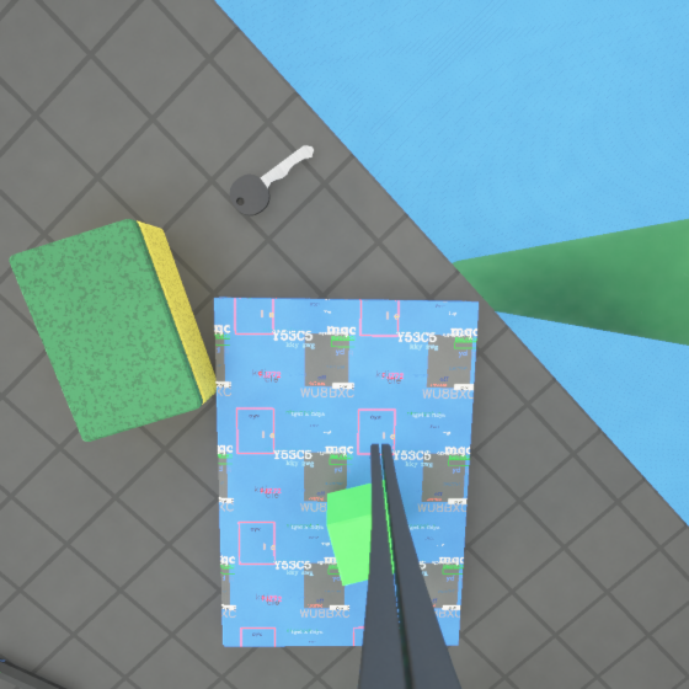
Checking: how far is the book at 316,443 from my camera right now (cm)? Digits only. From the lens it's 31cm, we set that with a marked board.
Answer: 31
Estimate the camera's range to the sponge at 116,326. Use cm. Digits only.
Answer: 26.6
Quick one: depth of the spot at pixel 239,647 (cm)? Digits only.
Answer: 35.2
